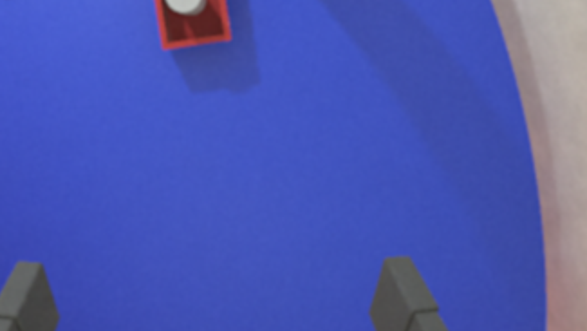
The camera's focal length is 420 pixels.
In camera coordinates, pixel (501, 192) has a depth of 56 centimetres.
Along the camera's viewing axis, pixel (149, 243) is 51 centimetres out.
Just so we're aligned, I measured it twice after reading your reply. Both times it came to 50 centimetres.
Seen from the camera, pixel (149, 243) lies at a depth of 50 centimetres.
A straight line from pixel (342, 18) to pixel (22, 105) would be 39 centimetres long.
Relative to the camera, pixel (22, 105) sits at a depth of 42 centimetres.
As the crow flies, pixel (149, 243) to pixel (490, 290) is 52 centimetres.
